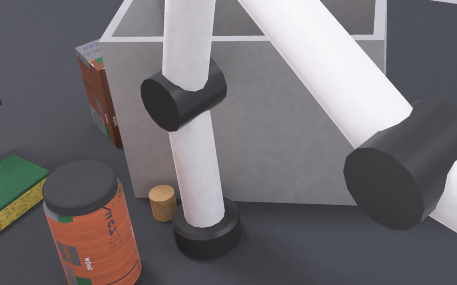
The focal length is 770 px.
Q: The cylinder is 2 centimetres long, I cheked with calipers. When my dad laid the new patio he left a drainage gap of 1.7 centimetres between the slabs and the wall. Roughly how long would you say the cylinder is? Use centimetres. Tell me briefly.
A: 2 cm.
